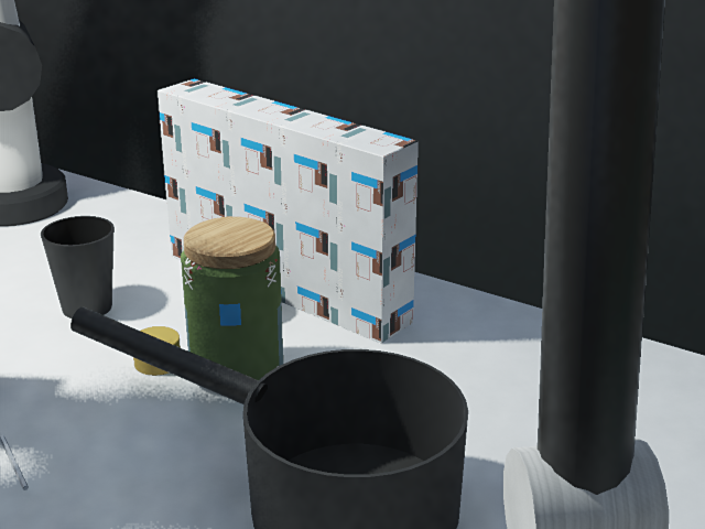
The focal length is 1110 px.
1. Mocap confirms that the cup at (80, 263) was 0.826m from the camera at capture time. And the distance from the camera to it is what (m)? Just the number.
0.826
